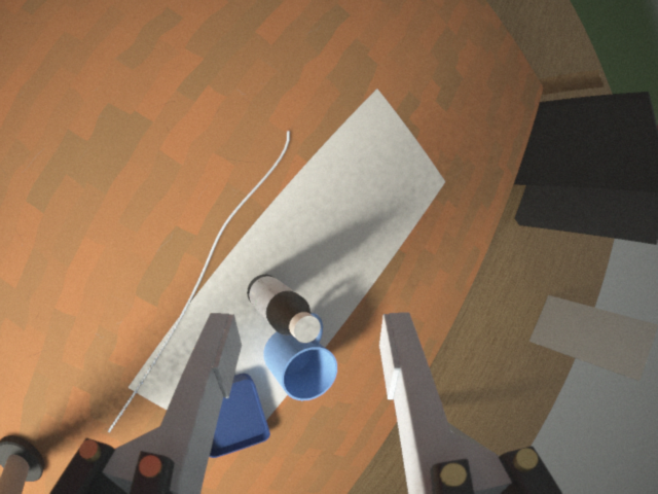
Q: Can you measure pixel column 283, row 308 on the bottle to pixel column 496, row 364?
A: 2.608 m
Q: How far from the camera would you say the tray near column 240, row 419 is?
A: 0.485 m
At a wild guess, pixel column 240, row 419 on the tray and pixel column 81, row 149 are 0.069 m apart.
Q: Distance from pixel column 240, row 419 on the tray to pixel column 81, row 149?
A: 0.462 m
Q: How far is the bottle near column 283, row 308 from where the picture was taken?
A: 0.365 m
